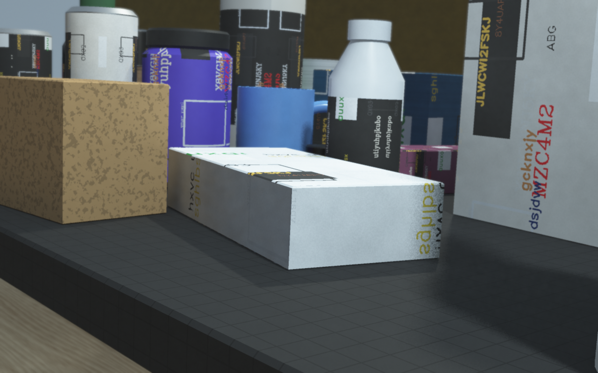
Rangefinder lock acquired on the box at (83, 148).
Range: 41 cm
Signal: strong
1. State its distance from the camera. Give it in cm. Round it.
41 cm
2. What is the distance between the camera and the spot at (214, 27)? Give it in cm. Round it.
465 cm
